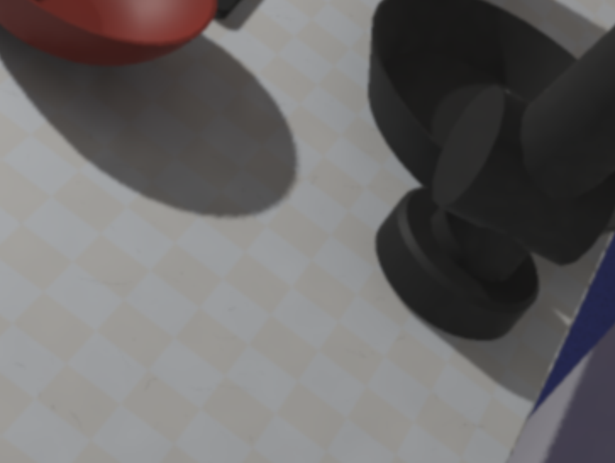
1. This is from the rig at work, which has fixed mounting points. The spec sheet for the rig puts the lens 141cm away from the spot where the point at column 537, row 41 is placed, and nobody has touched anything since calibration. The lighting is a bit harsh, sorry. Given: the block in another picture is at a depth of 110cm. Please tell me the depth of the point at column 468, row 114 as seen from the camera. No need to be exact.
115cm
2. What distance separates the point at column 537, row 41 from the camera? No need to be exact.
141cm
